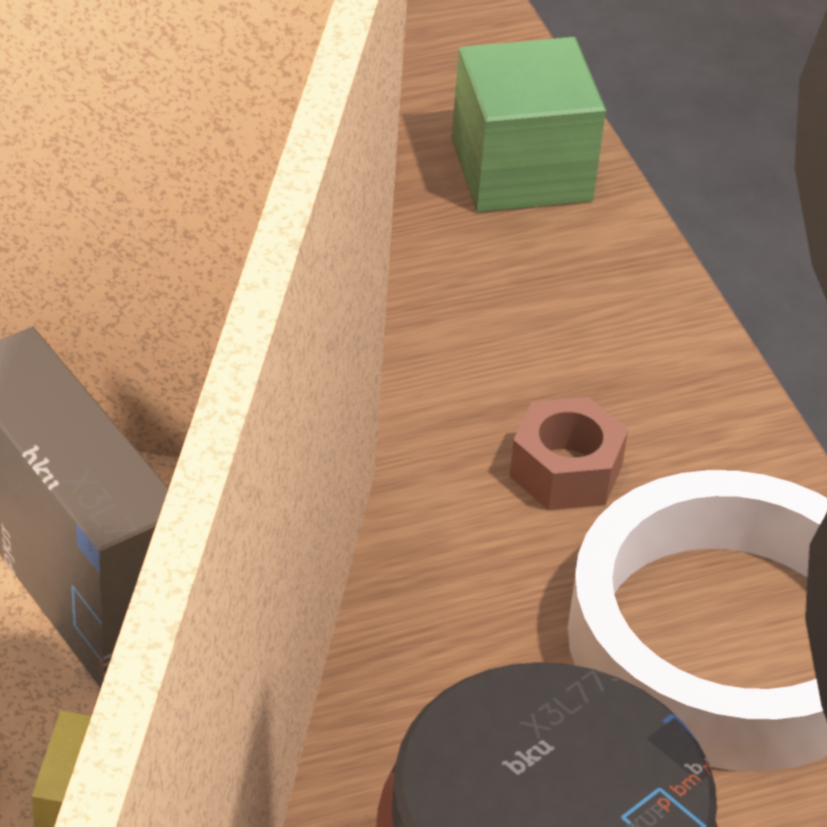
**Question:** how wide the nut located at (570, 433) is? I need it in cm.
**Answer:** The true width of the nut located at (570, 433) is 3.4 cm.

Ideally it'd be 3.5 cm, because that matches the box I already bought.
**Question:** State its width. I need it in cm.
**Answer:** The width across the nut located at (570, 433) works out to 3.4 cm.

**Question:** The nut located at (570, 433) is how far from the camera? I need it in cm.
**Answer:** Relative to the camera, the nut located at (570, 433) sits at a depth of 82.9 cm.

